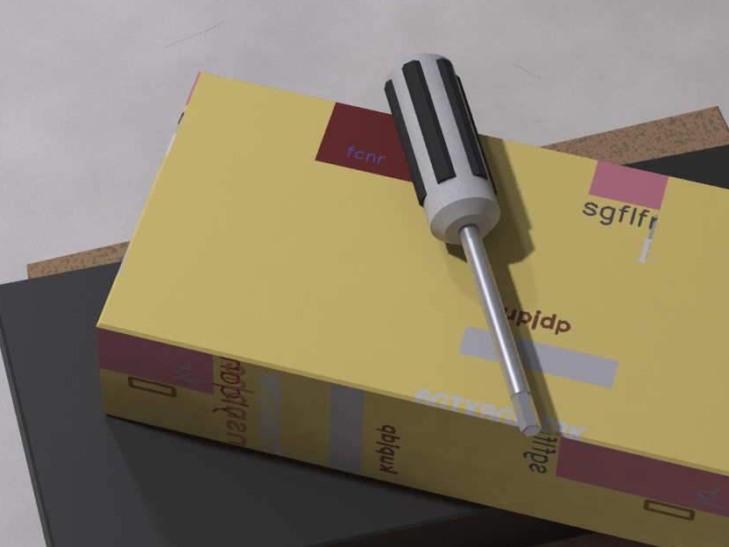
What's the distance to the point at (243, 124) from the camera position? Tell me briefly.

Somewhere near 75.4 cm.

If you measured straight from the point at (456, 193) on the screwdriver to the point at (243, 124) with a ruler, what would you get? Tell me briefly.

About 6.7 cm apart.

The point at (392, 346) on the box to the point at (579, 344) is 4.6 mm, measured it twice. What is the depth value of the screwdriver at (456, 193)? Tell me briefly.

Around 71.9 cm.

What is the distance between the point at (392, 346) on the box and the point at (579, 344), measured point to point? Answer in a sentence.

It looks closer to 4.6 cm, so I'd double-check that 4.6 mm.

